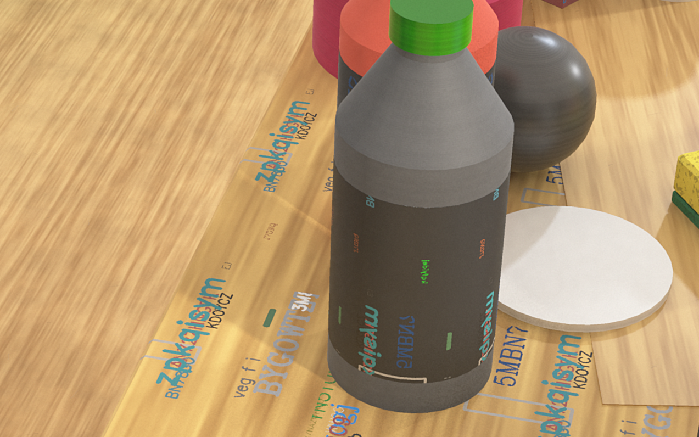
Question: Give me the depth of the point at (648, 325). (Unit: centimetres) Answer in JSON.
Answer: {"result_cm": 82}

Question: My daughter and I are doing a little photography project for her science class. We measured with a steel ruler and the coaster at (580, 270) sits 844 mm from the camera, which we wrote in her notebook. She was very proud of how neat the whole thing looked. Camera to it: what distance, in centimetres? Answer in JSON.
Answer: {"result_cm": 84.4}

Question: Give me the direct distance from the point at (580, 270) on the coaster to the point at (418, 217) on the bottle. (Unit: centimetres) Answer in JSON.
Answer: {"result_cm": 14.8}

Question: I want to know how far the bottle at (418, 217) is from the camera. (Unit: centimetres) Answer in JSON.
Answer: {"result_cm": 71.7}

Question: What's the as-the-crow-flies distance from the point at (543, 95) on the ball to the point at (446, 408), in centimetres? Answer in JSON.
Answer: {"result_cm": 16.8}

